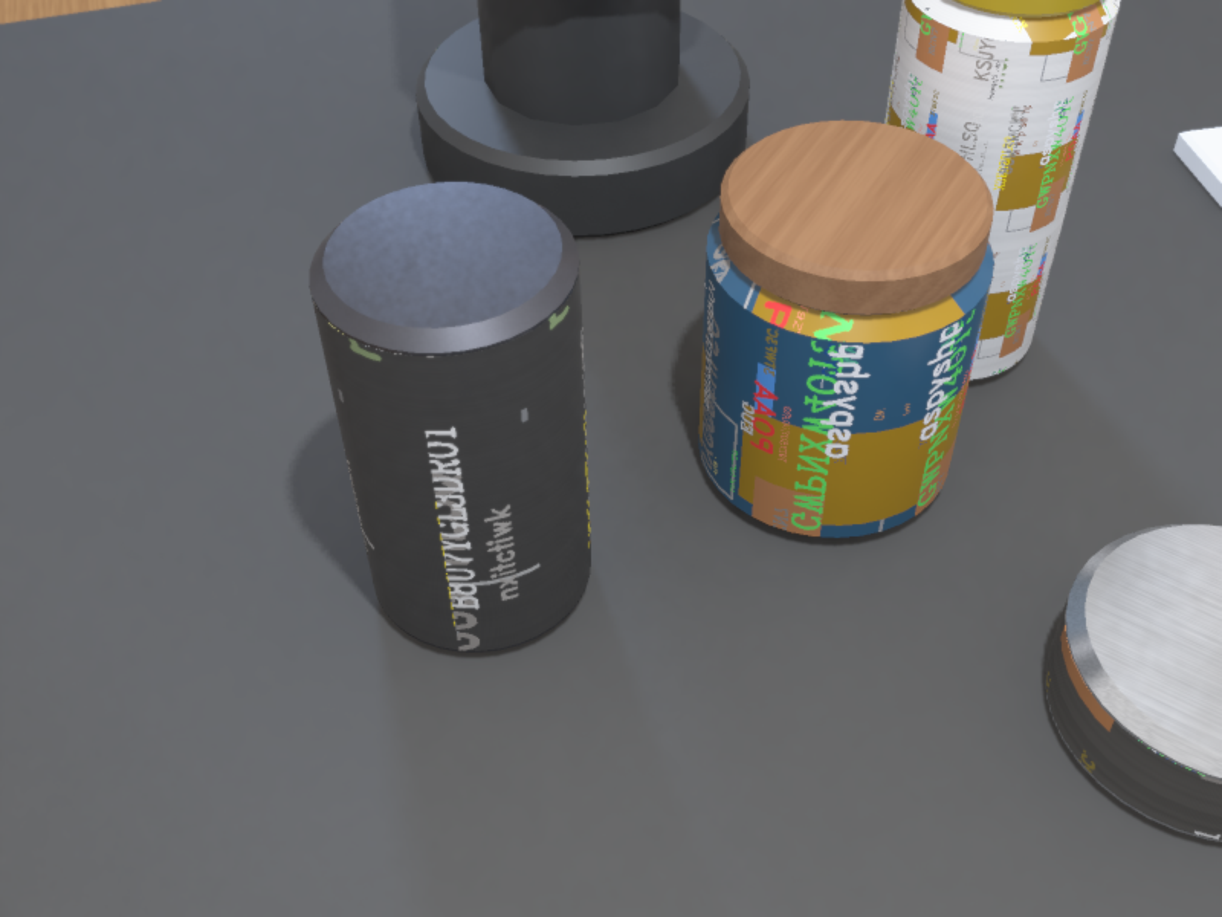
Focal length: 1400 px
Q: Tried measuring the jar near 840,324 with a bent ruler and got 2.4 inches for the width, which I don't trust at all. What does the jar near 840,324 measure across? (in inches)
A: approximately 3 inches
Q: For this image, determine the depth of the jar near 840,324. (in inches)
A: approximately 14.6 inches
